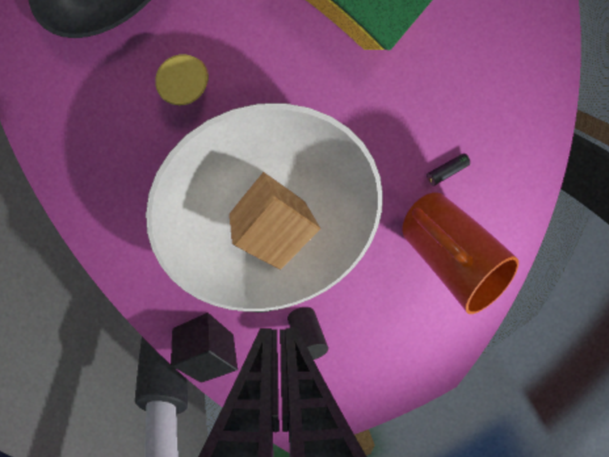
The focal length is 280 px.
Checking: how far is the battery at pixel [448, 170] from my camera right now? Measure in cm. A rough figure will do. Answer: about 24 cm
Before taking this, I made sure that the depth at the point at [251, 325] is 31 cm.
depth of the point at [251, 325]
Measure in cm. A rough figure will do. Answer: 31 cm
